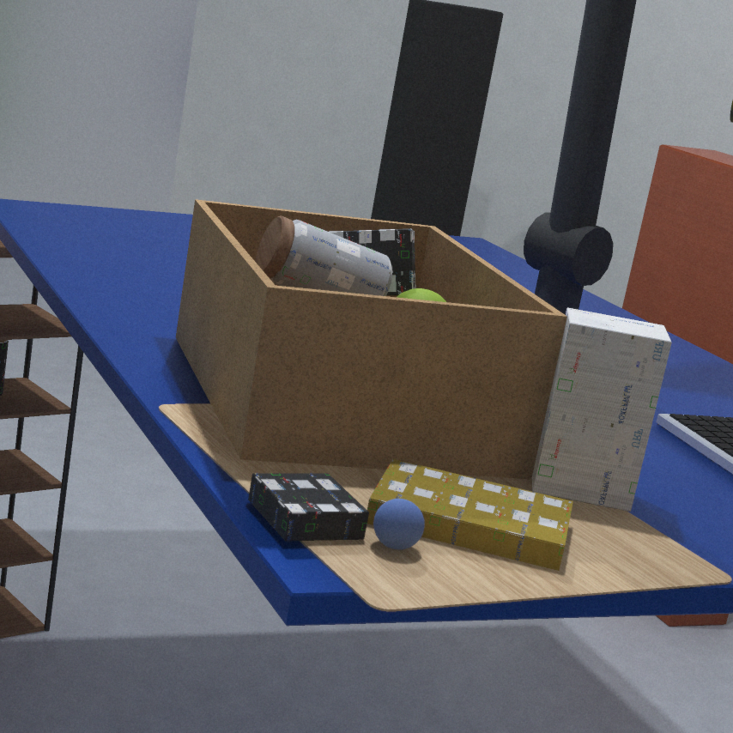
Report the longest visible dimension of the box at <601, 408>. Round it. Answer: 18 centimeters.
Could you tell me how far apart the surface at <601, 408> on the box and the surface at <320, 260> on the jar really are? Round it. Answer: 32 centimeters.
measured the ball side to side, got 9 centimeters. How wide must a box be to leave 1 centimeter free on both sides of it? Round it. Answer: 11 centimeters.
